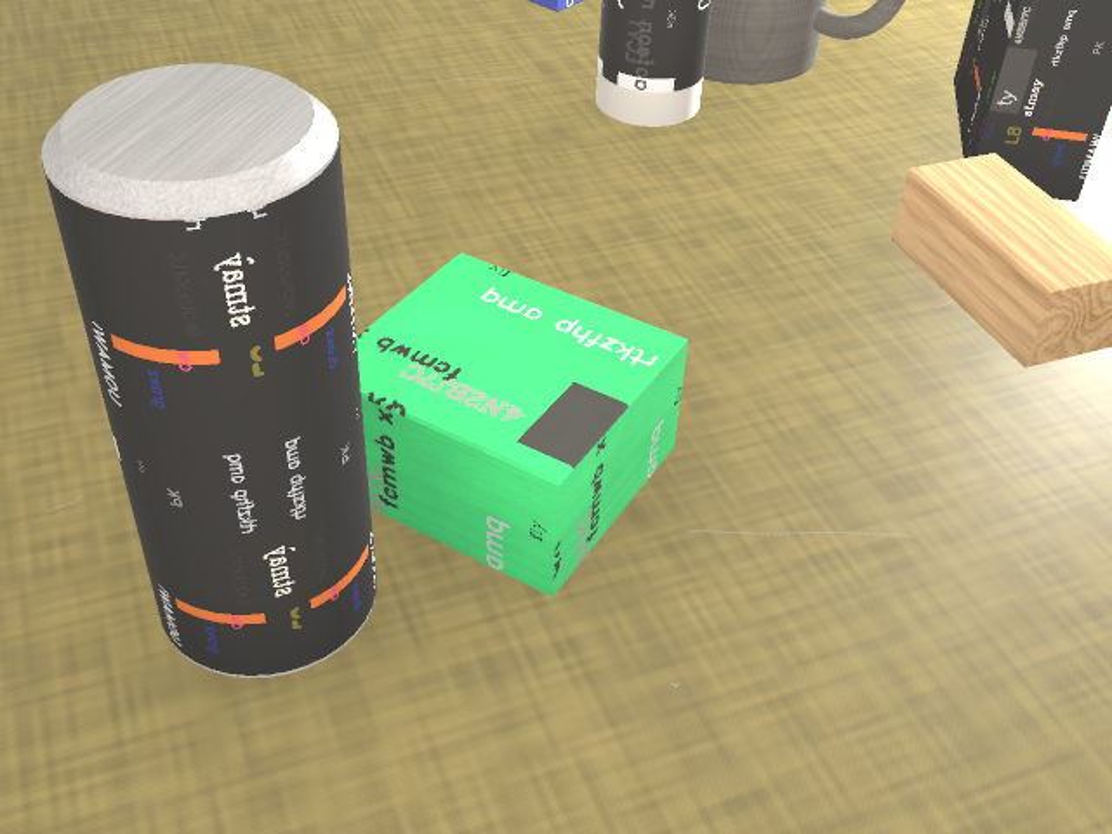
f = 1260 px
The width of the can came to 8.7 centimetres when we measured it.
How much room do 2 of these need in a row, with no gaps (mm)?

174

